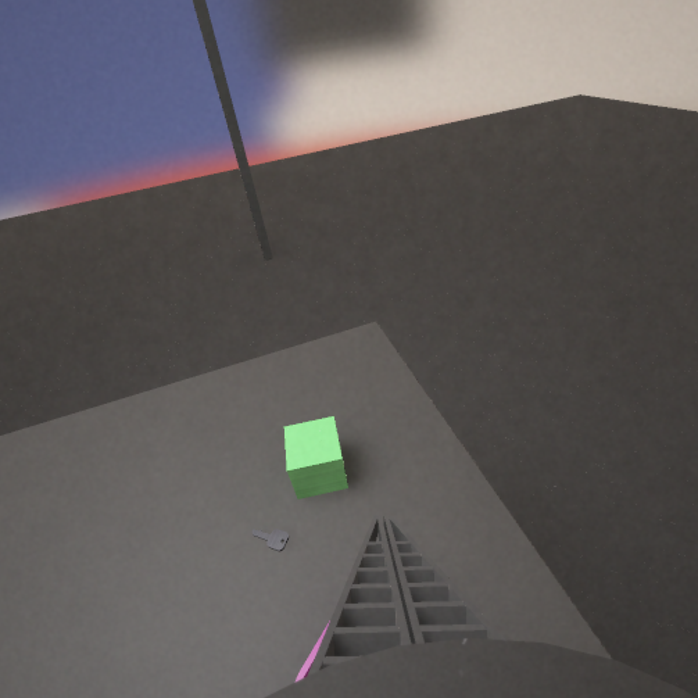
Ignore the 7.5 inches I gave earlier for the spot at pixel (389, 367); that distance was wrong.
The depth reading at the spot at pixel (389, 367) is 23.2 inches.
